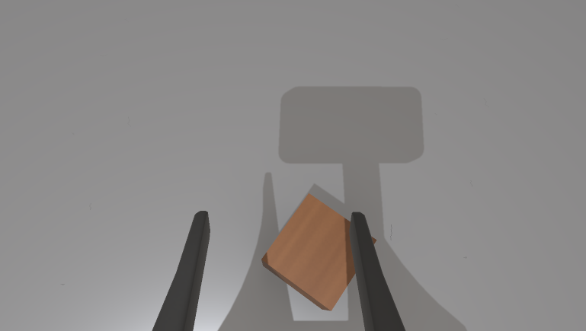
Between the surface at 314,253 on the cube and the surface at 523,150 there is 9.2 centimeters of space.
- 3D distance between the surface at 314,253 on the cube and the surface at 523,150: 9.2 centimeters
